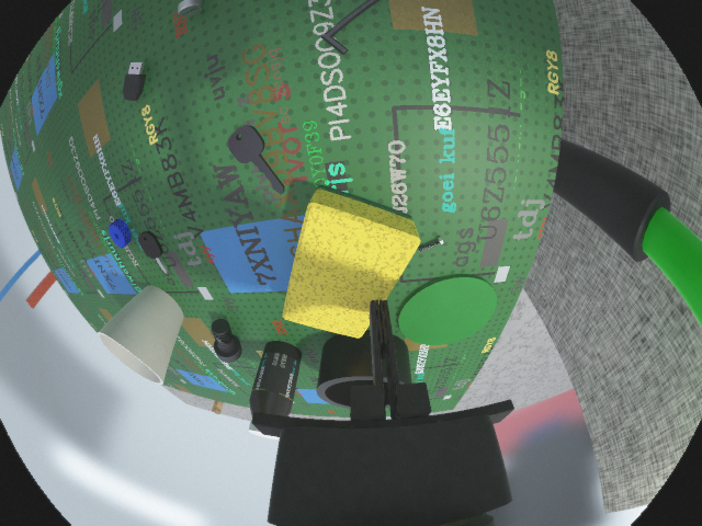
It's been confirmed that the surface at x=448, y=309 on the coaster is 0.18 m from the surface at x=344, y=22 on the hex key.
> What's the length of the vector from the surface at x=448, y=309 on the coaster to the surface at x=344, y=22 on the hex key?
0.18 m
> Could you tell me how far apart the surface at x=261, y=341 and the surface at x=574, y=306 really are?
About 0.52 m
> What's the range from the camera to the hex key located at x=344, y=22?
About 0.063 m
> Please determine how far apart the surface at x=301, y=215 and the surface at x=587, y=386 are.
About 0.53 m
